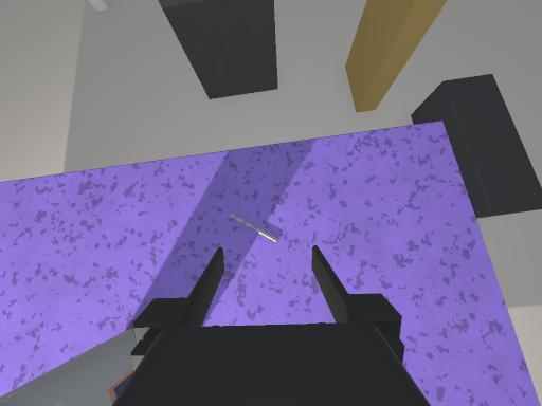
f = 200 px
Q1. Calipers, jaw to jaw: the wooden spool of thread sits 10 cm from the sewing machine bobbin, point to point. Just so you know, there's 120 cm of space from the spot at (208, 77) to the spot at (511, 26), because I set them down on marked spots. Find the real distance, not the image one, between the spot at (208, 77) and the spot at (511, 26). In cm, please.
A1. 120

